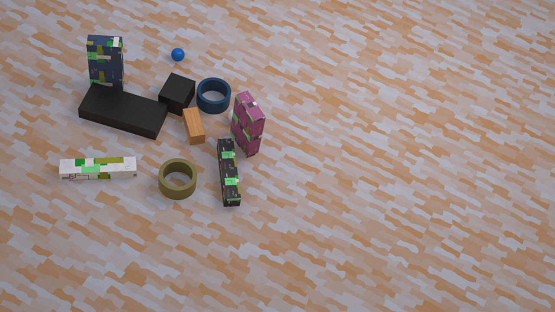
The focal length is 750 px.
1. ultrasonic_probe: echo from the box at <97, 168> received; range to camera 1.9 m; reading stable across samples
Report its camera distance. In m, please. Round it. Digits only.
1.9
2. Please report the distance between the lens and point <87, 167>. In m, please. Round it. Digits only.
1.9
